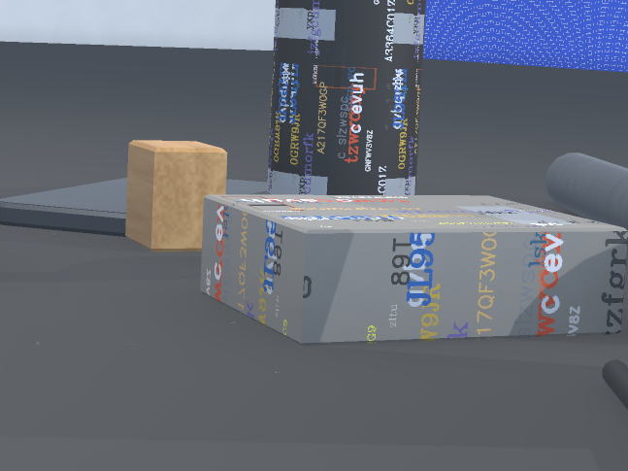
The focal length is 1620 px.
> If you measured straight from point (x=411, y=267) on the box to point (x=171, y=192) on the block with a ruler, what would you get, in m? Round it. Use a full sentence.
A straight line from point (x=411, y=267) on the box to point (x=171, y=192) on the block would be 0.15 m long.
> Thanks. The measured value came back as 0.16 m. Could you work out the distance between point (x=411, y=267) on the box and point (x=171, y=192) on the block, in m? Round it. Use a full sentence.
A string stretched from point (x=411, y=267) on the box to point (x=171, y=192) on the block would measure 0.16 m.
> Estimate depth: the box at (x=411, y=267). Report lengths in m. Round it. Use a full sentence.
The z-distance from the camera to the box at (x=411, y=267) is 0.42 m.
